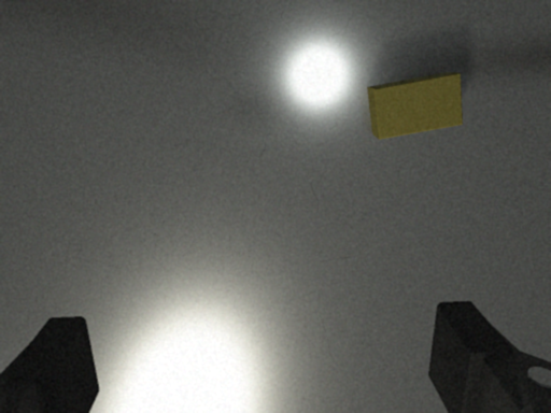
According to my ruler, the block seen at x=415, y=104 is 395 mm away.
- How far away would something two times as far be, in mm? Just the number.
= 790
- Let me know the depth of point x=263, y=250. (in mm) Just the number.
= 479
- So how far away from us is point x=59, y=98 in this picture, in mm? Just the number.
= 429
